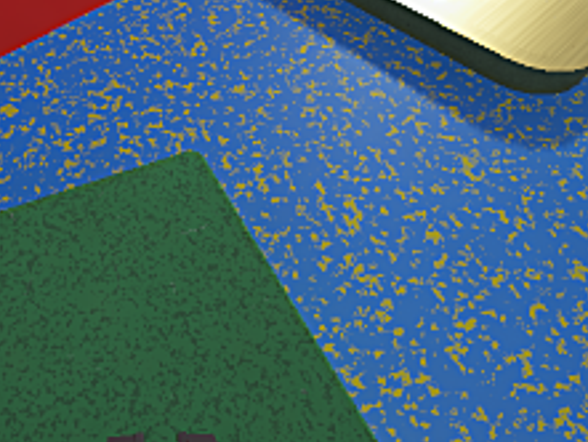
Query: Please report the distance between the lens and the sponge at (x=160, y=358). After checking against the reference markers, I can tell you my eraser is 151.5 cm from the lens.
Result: 12.3 cm
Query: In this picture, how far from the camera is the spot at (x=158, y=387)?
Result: 12 cm
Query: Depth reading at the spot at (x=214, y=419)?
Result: 11.9 cm
